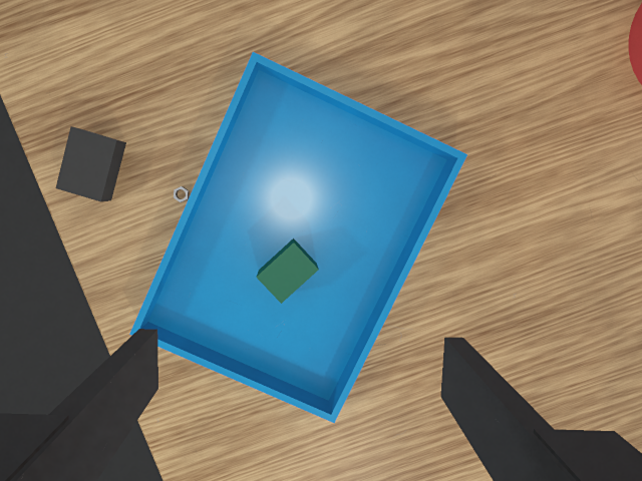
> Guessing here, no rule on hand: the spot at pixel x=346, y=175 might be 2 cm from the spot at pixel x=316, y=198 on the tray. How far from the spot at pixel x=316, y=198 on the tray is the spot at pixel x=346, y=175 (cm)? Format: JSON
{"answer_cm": 2.6}
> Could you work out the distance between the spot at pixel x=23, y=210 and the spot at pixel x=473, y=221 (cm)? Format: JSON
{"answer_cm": 120}
